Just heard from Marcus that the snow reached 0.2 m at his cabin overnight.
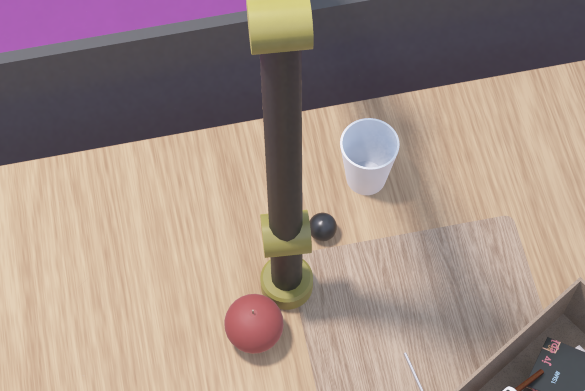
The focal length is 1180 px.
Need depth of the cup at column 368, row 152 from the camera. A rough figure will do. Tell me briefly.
Close to 1.8 m.
